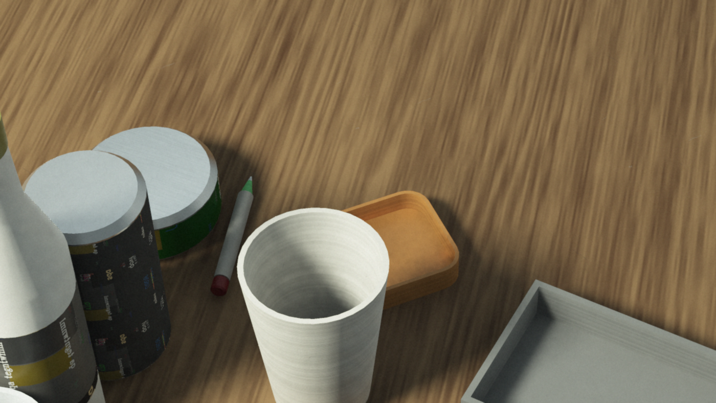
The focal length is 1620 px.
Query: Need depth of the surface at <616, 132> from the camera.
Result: Roughly 101.8 cm.
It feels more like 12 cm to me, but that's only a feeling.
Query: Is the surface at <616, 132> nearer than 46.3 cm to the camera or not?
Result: No.
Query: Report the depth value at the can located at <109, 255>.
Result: Roughly 82 cm.
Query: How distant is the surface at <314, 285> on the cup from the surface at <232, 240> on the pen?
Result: Roughly 9.7 cm.
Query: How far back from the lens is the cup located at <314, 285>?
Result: Roughly 87.3 cm.
